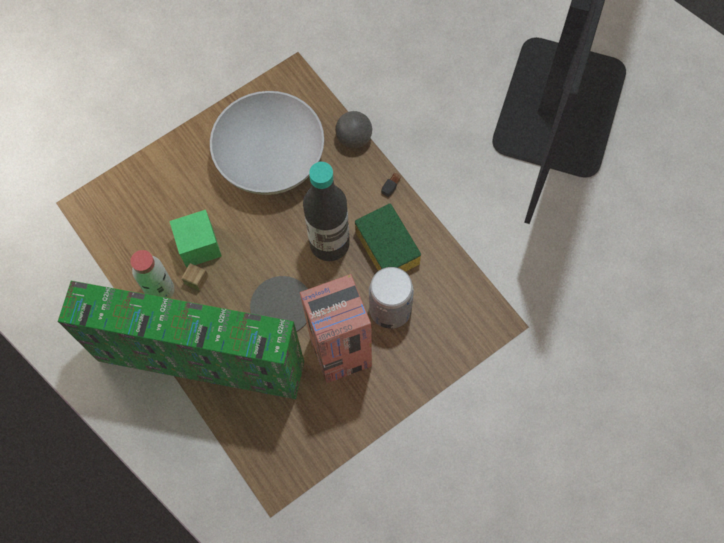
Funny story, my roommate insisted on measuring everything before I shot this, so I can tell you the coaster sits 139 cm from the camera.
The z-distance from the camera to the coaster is 139 cm.
